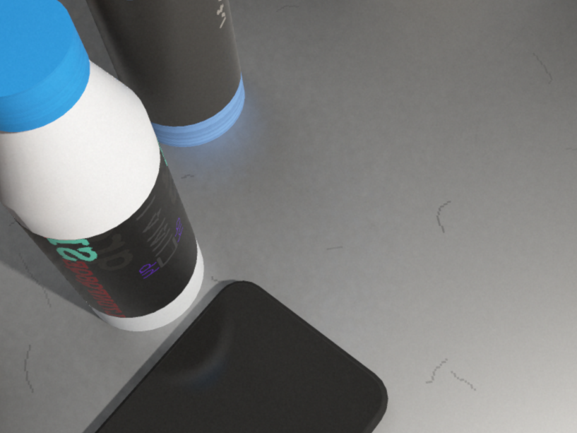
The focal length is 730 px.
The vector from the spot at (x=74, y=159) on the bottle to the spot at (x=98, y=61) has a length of 0.162 m.
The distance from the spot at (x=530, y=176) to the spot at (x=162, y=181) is 0.148 m.
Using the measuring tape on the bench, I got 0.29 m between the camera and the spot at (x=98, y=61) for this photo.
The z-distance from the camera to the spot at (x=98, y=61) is 0.29 m.
